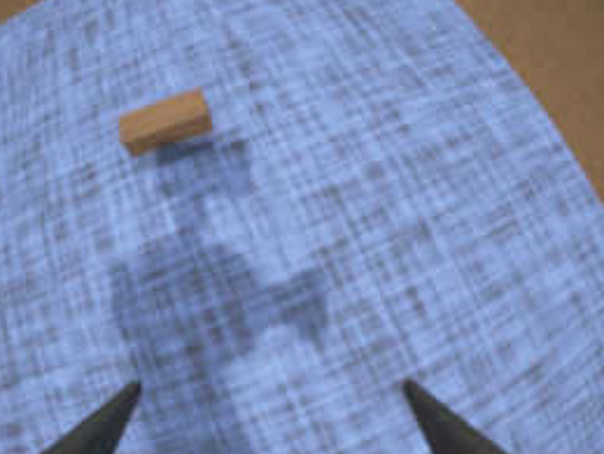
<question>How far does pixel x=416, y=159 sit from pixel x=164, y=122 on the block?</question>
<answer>about 0.172 m</answer>
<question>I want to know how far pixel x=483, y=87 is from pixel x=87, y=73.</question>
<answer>about 0.331 m</answer>
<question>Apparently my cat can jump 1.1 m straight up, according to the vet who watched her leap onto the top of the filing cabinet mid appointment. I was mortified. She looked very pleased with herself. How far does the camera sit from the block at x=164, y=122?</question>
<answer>about 0.254 m</answer>
